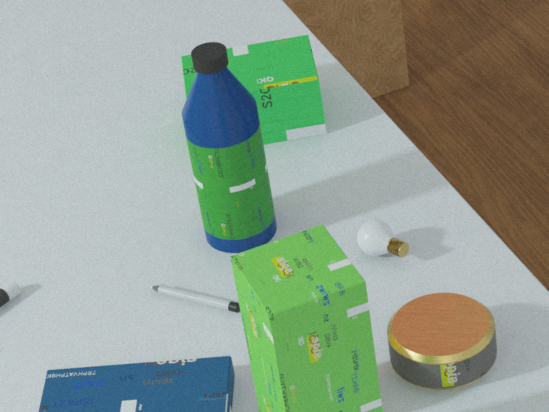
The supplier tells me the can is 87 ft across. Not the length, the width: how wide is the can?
That 87 ft doesn't fit this picture. I'd estimate 0.3 ft.

